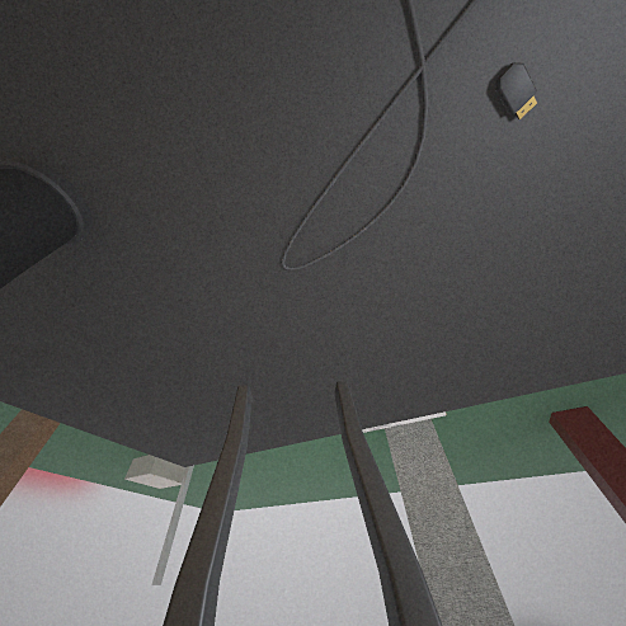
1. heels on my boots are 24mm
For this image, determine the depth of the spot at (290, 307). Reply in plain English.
Somewhere near 397mm.
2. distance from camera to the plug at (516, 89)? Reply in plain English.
It's 241mm away.
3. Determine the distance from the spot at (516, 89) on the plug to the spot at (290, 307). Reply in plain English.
Close to 325mm.
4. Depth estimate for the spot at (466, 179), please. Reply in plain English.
Close to 293mm.
